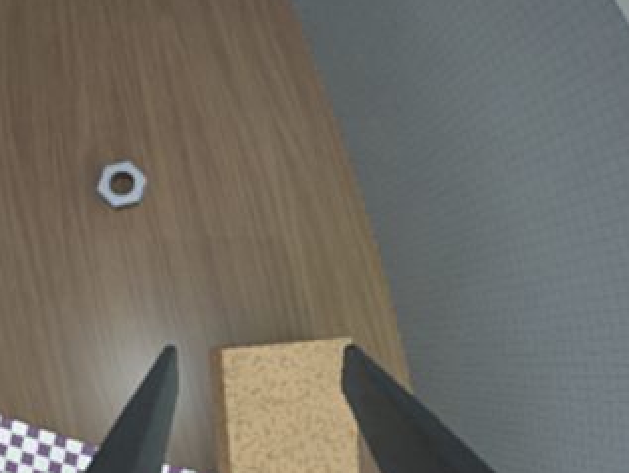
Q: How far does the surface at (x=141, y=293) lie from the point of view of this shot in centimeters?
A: 30.3 cm.
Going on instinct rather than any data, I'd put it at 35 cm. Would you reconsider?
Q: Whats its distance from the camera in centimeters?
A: 30.3 cm.
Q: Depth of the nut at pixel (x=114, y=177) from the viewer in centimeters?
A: 30.7 cm.
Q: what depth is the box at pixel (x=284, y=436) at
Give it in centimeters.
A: 26.3 cm.
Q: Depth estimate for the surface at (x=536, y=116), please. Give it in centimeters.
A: 49.4 cm.
